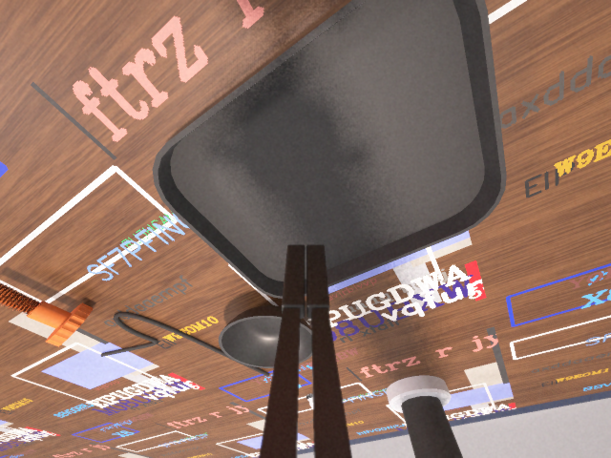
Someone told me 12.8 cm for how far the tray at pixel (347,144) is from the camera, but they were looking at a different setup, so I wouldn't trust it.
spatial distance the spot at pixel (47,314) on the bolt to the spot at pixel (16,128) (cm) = 16.6
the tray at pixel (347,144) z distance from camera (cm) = 15.3
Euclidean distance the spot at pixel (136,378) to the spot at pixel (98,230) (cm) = 27.1
